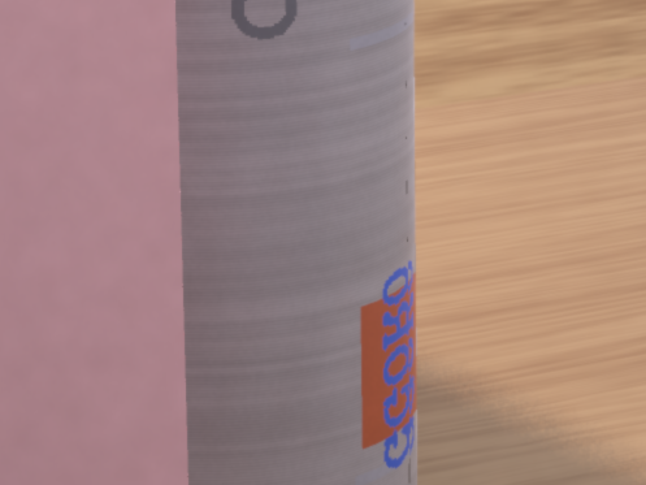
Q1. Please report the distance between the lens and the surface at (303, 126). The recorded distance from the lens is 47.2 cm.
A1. The camera is 47.2 cm from the surface at (303, 126).

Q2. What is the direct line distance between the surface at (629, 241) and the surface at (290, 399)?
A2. Straight line: 21.8 cm.

